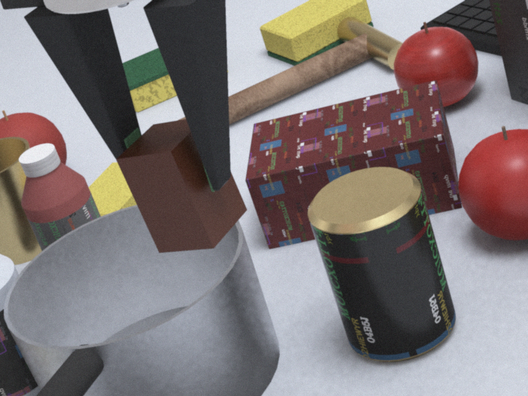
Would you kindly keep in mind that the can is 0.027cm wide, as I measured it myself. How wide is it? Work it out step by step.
0.027cm can't be right, so I'll go by the picture.
Depth ≈ 81.8 cm
Edge pixels: (329, 280), (438, 249)
Apparent size = √((438 − 329)² + (280 − 249)²) = 113 px
Focal length ≈ 1270 px
True size = depth × apparent size / focal length = 81.8 × 113 / 1270 = 7.3 cm
